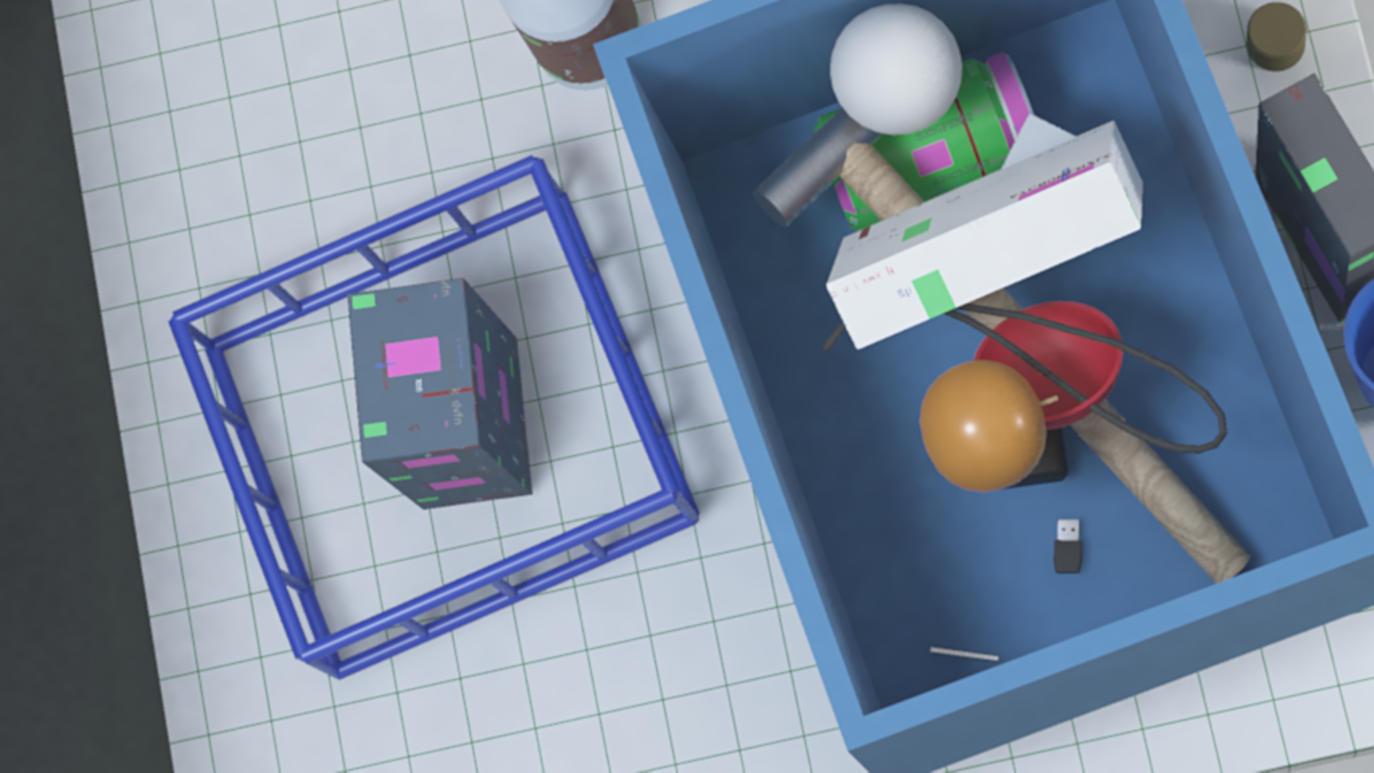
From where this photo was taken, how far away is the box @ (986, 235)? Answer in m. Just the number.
1.87

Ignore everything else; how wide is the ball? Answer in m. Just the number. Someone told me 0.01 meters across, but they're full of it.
0.07

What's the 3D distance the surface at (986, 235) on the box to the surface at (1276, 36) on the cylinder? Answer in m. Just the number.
0.31

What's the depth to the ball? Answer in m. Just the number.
1.95

